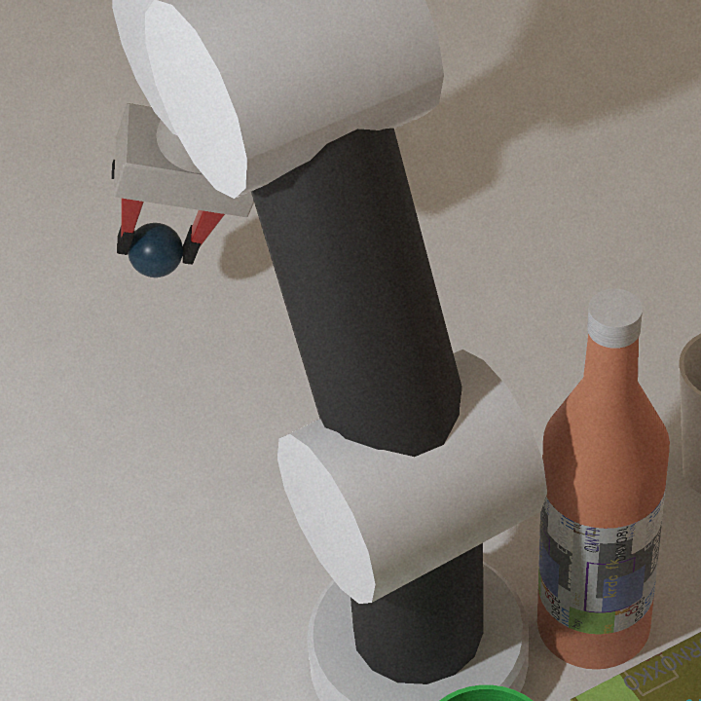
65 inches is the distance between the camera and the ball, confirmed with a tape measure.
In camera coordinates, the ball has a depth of 65 inches.
